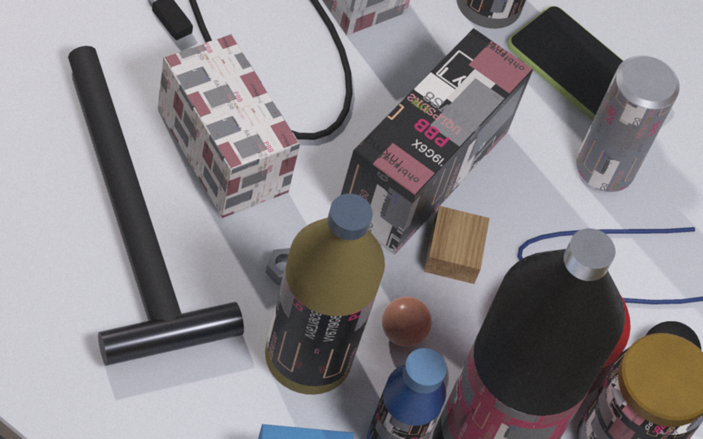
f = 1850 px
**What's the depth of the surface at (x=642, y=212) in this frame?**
The surface at (x=642, y=212) sits about 5 ft away.

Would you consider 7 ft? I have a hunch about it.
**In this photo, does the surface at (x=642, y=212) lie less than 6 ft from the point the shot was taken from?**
Yes

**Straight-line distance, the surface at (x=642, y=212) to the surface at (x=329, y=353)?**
Straight line: 1 ft.

